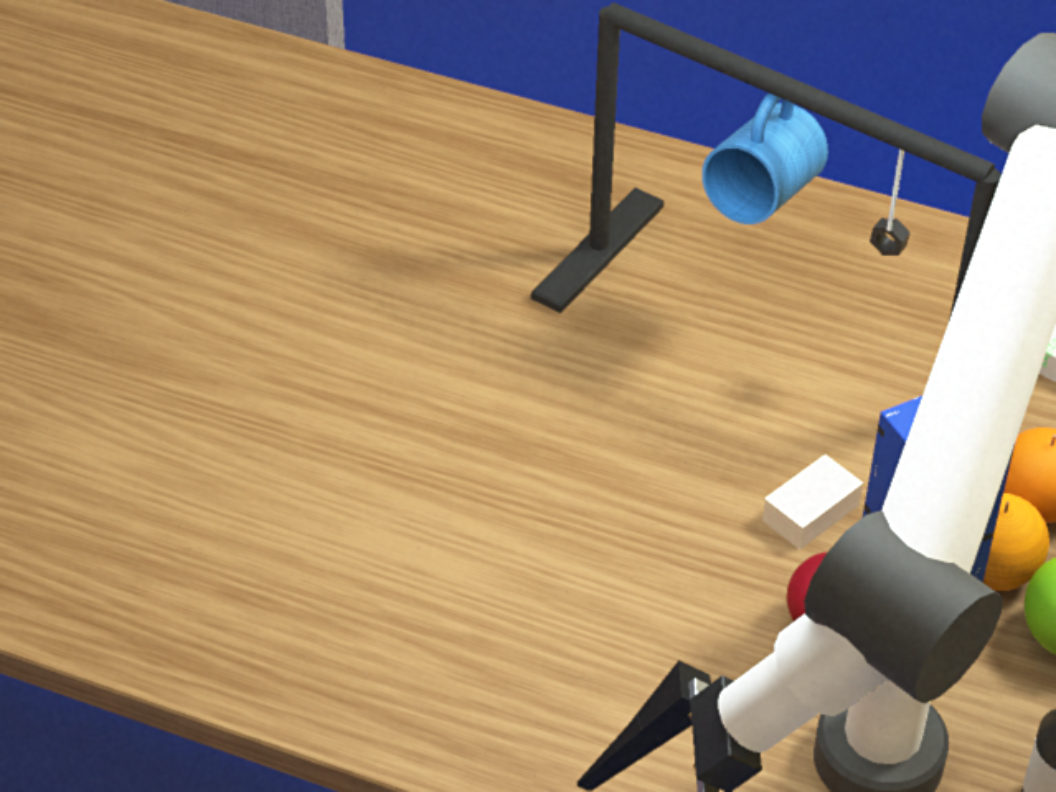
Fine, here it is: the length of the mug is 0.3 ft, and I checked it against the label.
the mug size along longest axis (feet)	0.3
